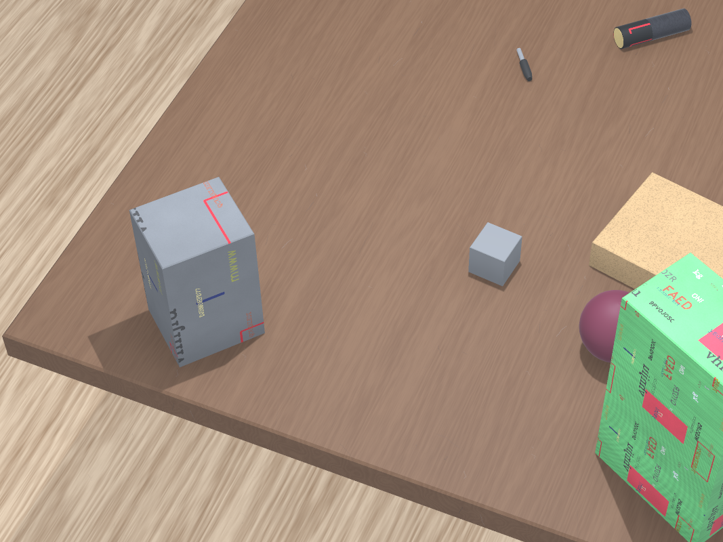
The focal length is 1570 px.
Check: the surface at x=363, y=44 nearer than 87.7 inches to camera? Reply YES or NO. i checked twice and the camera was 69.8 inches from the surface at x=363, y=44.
YES
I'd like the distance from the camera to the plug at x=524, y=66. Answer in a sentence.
The range from the camera to the plug at x=524, y=66 is 68.2 inches.
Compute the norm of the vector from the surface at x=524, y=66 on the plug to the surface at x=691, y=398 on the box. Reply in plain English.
Straight-line distance, the surface at x=524, y=66 on the plug to the surface at x=691, y=398 on the box: 23.6 inches.
